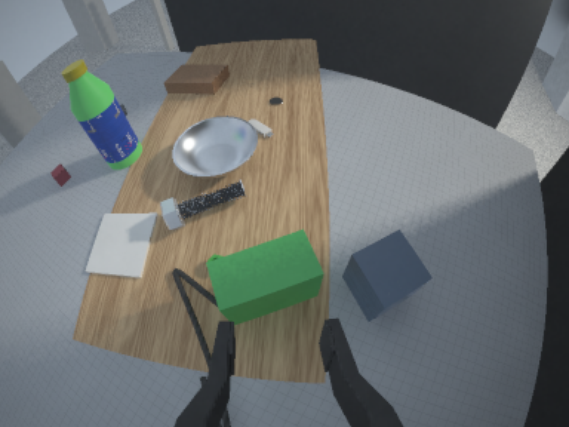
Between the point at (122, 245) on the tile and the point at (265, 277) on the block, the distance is 7 inches.
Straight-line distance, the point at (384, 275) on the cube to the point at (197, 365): 7 inches.
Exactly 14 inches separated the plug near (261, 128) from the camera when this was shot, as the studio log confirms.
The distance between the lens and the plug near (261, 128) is 14 inches.
